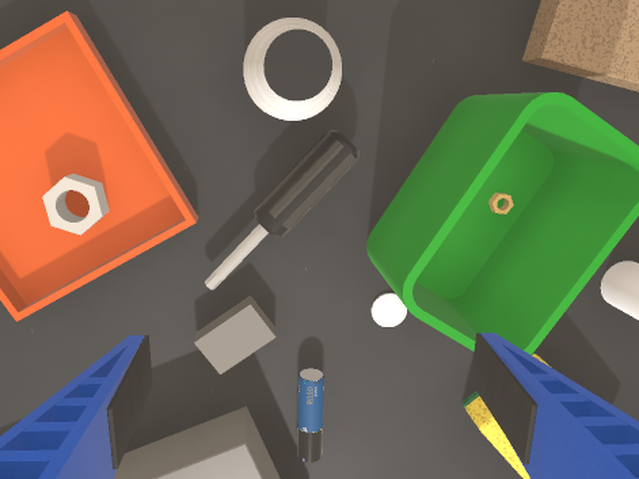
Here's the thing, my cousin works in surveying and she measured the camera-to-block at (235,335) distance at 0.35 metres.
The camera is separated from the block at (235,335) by 0.35 metres.
